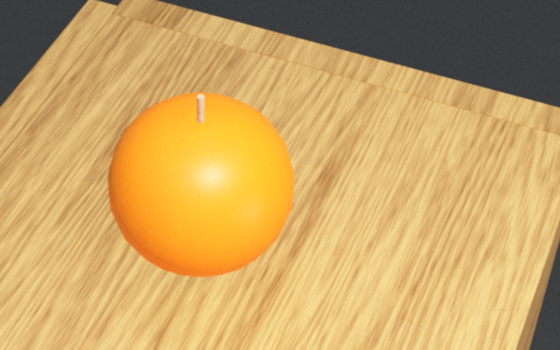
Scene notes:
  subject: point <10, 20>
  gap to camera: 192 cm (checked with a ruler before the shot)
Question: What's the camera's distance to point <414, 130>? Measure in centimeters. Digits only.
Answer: 40.2

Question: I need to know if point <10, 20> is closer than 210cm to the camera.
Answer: Yes

